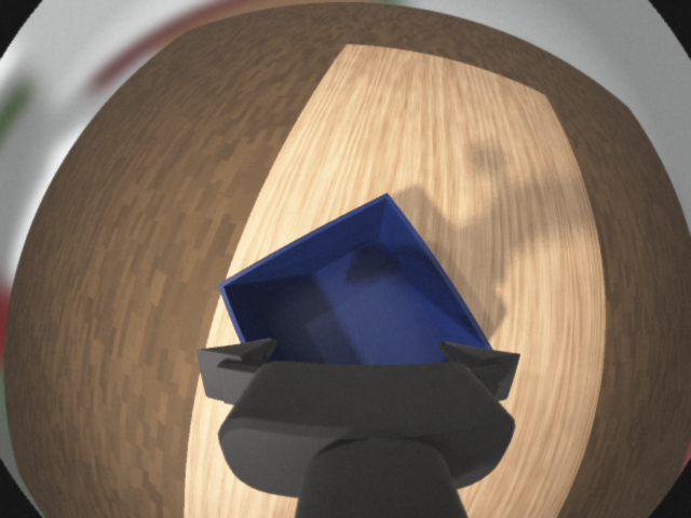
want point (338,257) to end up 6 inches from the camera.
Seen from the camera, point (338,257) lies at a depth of 9 inches.
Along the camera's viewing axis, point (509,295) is 9 inches out.
